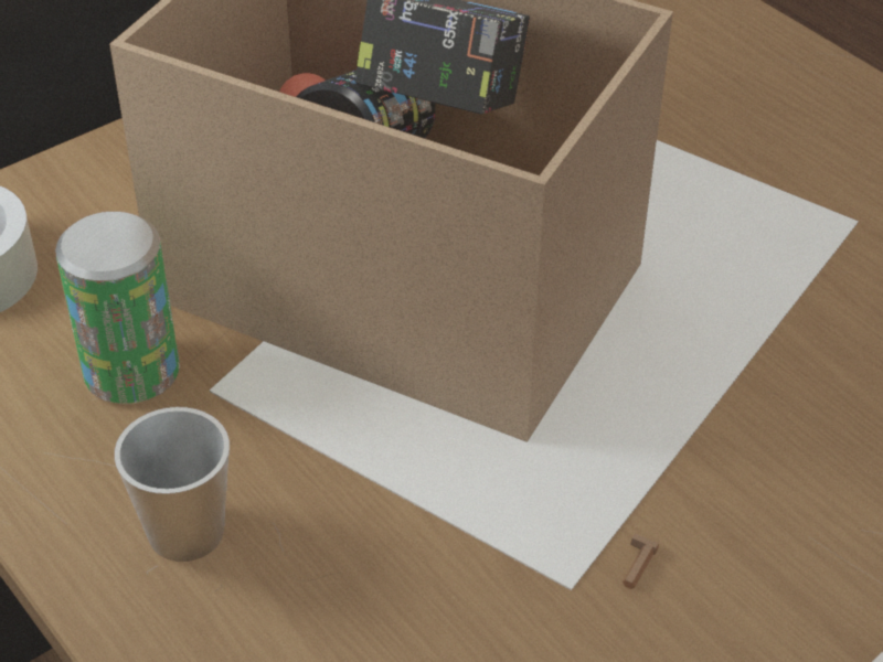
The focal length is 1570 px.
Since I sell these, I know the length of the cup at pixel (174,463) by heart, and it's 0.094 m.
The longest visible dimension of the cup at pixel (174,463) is 0.094 m.
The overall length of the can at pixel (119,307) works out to 0.132 m.
